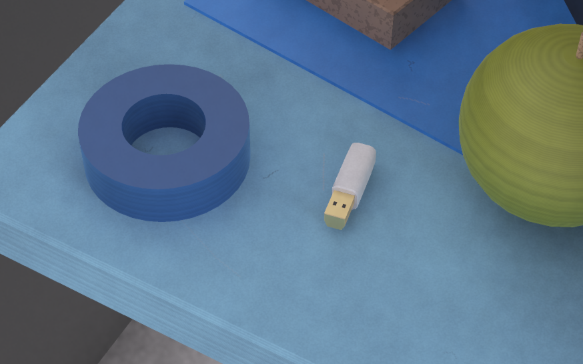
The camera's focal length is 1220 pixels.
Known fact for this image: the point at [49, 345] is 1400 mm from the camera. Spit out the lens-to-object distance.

1400 mm

